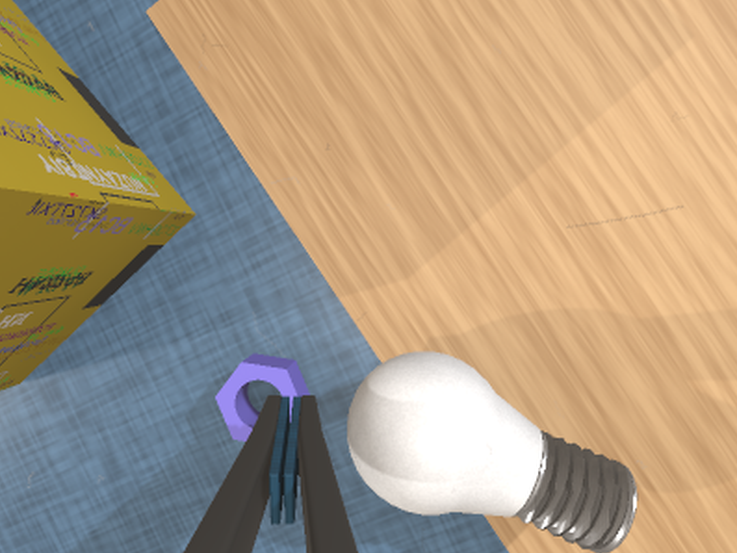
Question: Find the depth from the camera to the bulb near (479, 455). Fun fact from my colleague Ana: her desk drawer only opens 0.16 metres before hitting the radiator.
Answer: ~0.129 metres

